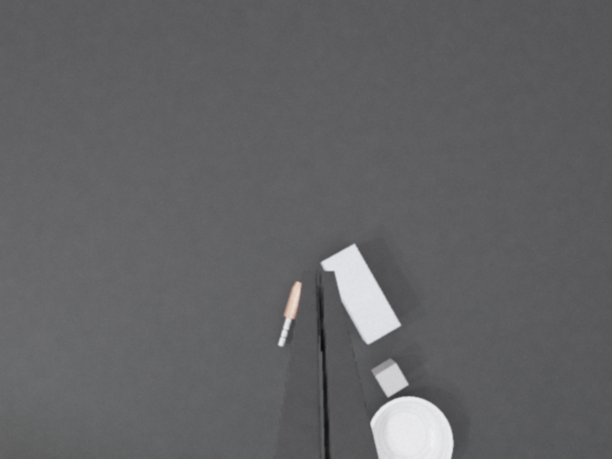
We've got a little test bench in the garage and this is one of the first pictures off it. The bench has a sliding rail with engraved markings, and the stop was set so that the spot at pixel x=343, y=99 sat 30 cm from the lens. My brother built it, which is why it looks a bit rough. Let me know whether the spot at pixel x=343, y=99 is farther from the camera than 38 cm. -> No.
